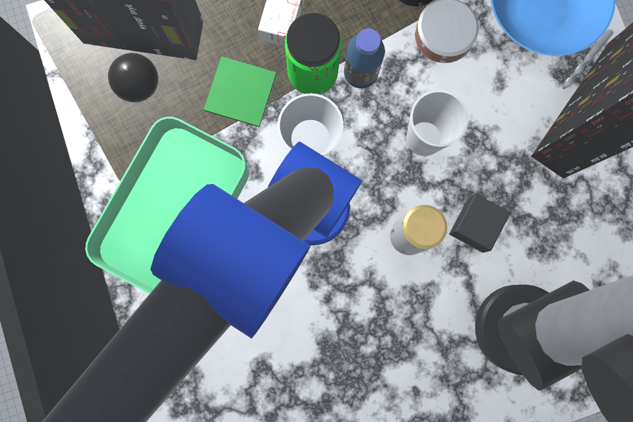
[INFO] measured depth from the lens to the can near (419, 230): 0.766 m
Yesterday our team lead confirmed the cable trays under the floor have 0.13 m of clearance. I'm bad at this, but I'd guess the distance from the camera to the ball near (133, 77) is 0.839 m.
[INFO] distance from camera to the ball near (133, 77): 0.856 m
